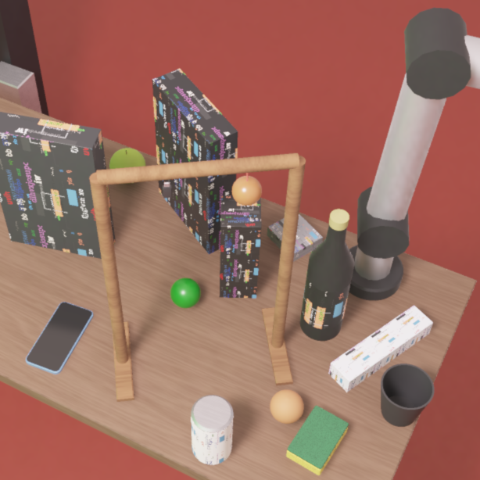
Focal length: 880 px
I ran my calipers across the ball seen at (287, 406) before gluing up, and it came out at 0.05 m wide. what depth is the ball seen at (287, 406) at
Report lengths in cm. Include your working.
Real span ≈ 5.0 cm (as stated)
Endpoints: (275, 395), (298, 418)
Span in pixels = √((298 - 275)² + (418 - 395)²) = 33 px
Distance = focal length · real span / span in pixels = 880 · 5.0 / 33 = 133.3 cm
